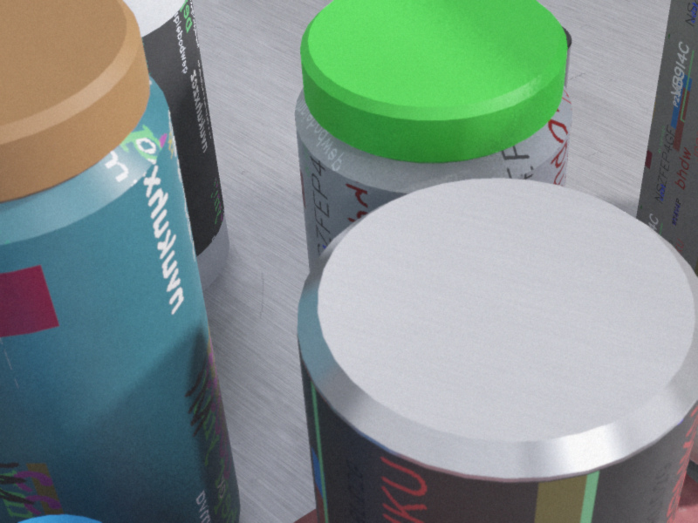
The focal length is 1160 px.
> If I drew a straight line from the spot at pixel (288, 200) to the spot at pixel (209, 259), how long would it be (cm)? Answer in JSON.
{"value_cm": 4.7}
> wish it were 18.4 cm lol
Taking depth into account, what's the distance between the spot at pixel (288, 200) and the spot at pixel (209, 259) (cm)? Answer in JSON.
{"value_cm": 4.7}
